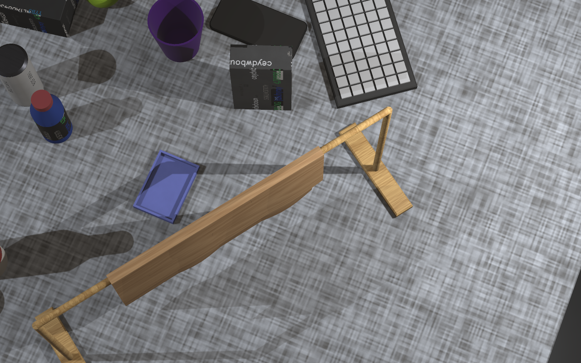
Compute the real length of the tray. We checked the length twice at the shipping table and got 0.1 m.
0.1 m

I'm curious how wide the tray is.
0.07 m

